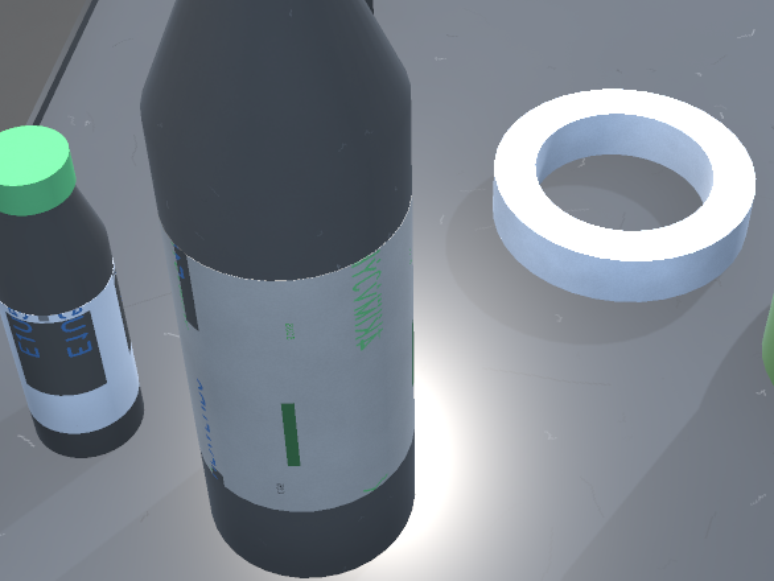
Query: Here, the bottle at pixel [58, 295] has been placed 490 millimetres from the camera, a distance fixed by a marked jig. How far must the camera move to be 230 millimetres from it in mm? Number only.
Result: 260
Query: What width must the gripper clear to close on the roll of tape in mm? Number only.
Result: 108
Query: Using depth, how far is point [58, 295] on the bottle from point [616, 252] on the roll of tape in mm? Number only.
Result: 226
